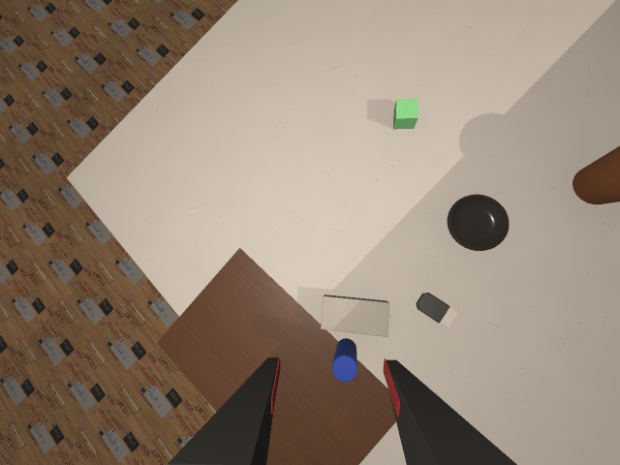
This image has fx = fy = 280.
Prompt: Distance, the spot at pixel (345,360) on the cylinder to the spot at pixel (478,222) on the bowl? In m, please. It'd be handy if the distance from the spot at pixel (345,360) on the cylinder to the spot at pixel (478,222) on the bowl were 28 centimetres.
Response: 0.266 meters

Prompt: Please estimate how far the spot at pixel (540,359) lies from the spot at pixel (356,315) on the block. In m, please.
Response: 0.244 meters

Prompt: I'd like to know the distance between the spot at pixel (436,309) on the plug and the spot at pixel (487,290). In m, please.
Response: 0.078 meters

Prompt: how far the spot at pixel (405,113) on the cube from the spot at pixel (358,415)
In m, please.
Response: 0.431 meters

